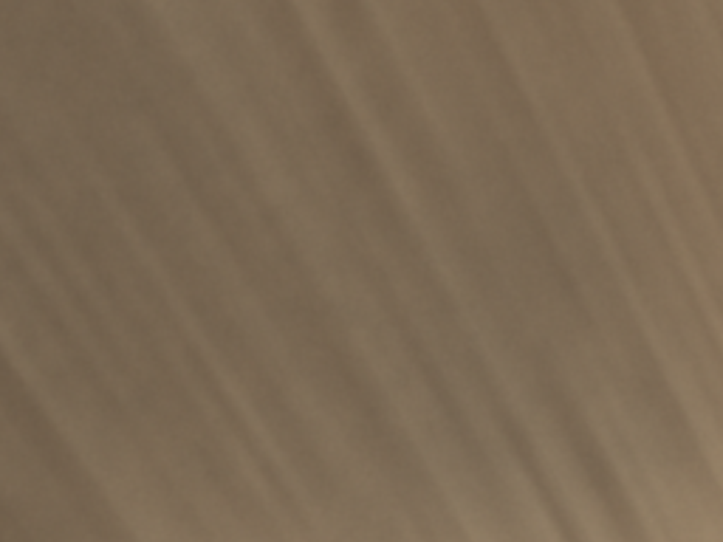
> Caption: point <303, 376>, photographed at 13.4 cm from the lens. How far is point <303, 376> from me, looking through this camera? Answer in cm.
13.4 cm from the camera.
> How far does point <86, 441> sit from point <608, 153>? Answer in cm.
Straight line: 6.2 cm.
